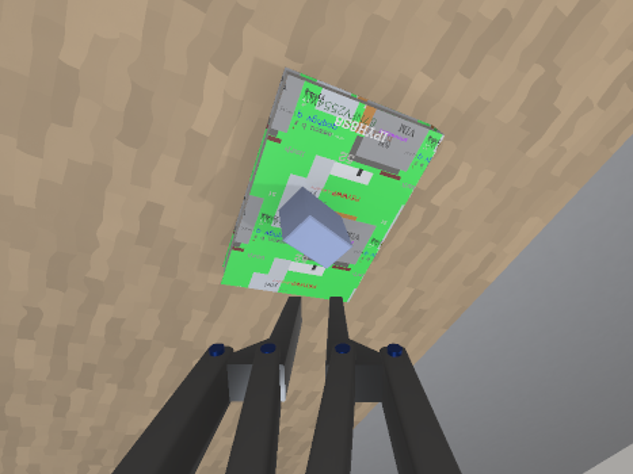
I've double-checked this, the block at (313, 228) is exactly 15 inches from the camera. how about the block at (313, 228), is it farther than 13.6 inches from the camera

yep

